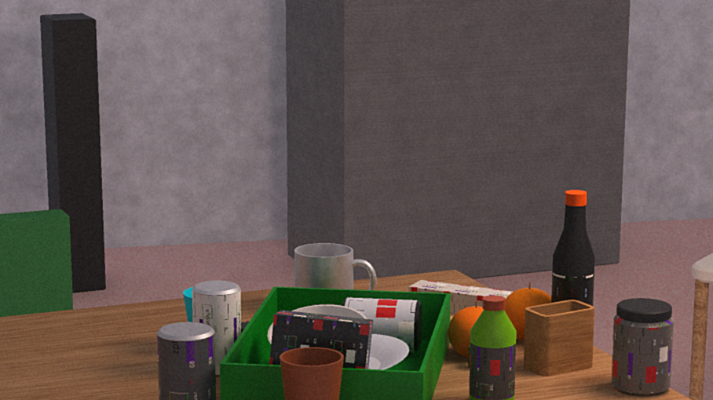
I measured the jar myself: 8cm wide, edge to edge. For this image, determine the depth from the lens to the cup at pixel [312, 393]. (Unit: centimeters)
Roughly 230cm.
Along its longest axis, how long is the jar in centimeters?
Roughly 13cm.
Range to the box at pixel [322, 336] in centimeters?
Roughly 243cm.
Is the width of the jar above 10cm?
No.
